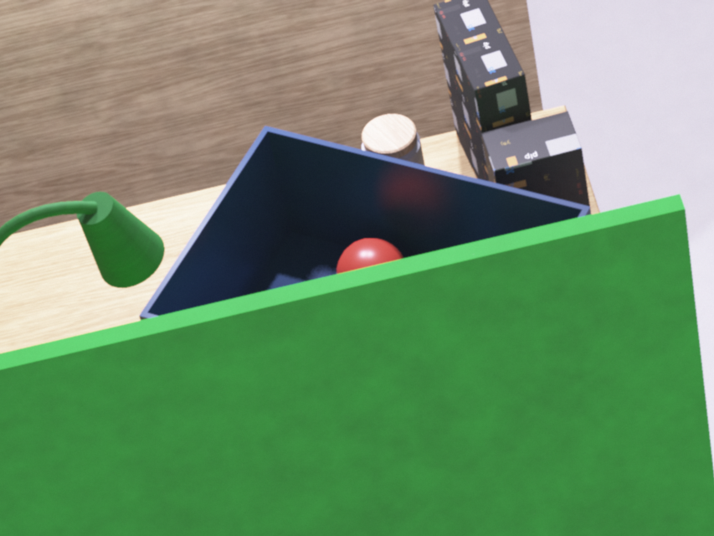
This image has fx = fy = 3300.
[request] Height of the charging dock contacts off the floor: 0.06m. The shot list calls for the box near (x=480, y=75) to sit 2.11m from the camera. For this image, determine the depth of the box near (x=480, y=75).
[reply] 3.66m
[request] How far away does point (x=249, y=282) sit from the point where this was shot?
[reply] 3.77m
